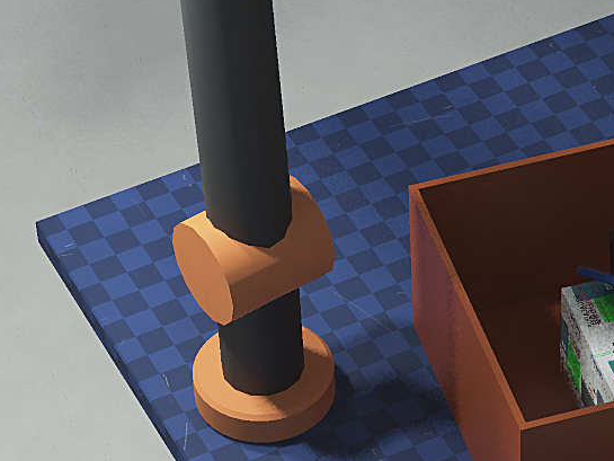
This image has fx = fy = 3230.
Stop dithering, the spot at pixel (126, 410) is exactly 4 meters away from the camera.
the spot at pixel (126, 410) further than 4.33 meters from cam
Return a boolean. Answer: false
